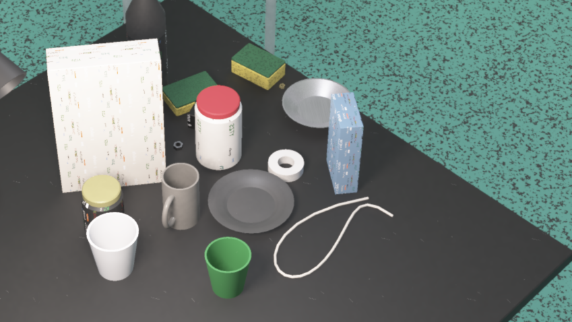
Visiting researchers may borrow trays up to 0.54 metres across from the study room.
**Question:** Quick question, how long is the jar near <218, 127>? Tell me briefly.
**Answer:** 0.16 metres or so.

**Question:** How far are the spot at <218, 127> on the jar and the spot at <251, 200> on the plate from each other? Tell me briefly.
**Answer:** It comes to 0.15 metres.

